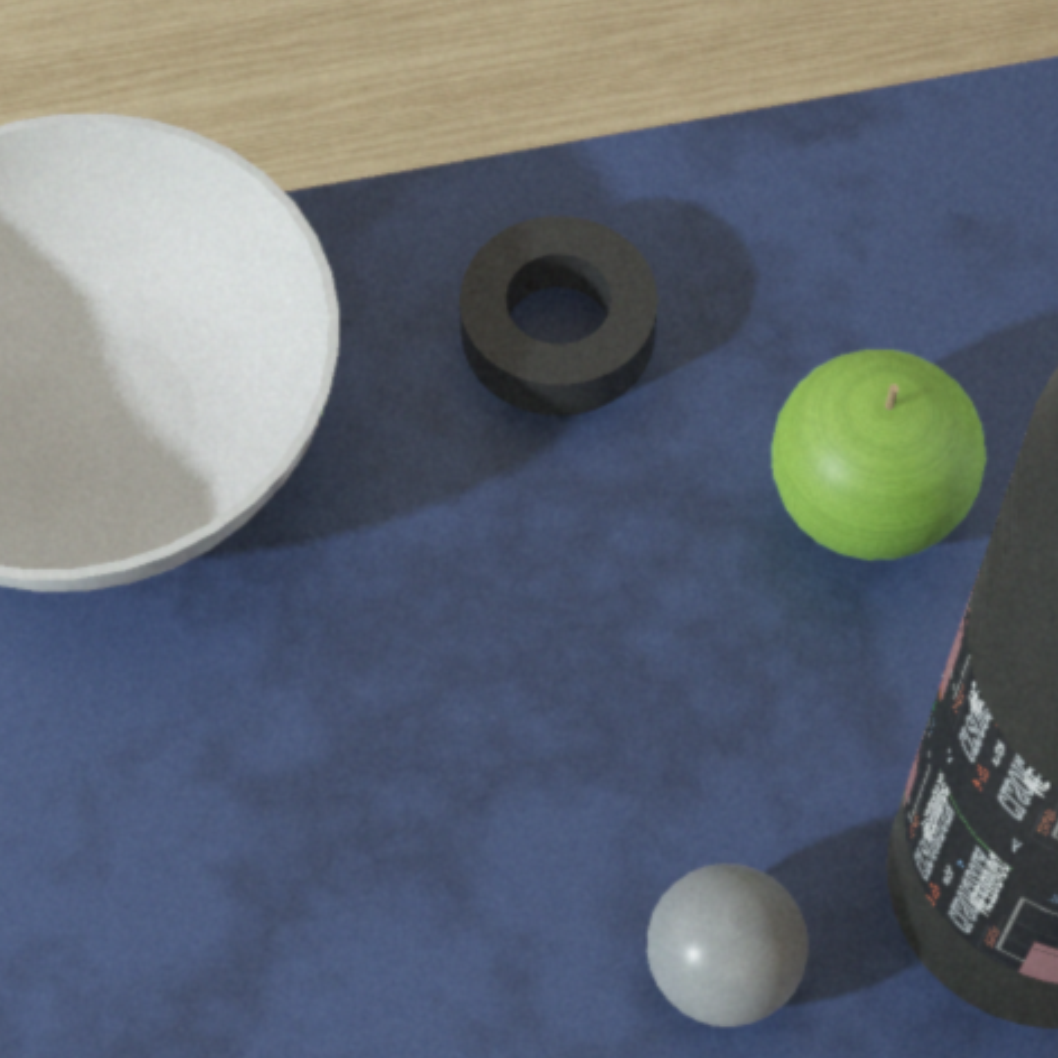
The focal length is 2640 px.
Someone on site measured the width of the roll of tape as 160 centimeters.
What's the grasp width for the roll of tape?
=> About 5.9 centimeters, going by the photo. Is 160 centimeters a typo?
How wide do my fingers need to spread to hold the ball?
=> 4.1 centimeters.
